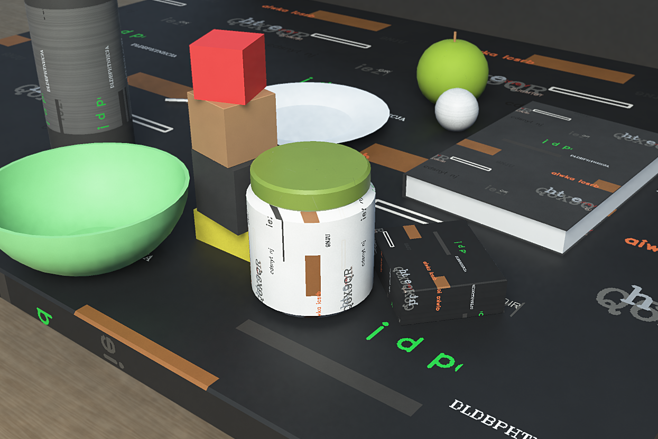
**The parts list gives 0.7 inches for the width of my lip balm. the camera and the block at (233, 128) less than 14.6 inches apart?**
No.

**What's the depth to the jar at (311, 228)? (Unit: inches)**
20.5

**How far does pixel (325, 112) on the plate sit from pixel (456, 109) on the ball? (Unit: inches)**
5.6

